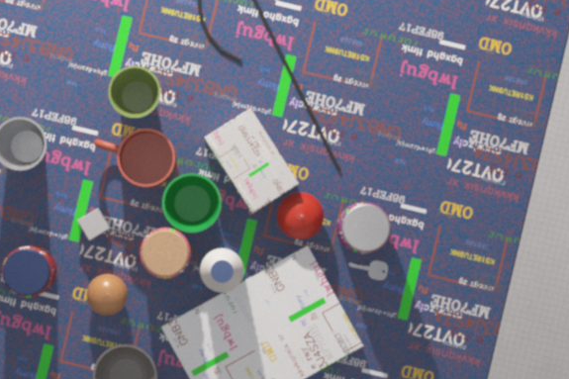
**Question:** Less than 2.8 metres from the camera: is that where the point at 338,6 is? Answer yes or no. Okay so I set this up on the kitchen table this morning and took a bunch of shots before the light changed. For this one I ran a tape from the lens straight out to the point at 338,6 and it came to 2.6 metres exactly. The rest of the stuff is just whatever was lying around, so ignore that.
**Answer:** yes

